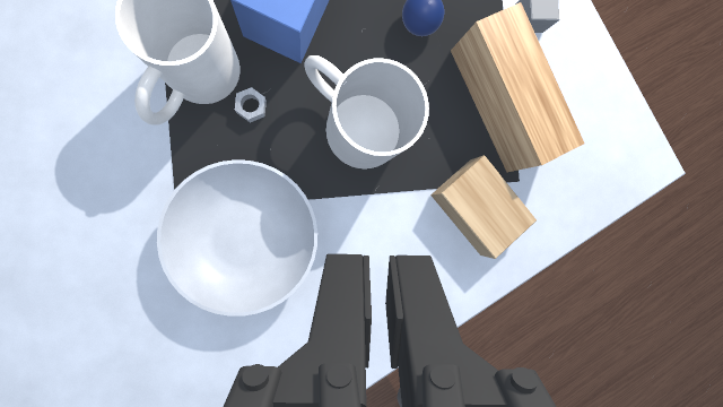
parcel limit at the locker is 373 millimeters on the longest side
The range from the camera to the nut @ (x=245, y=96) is 375 millimeters.
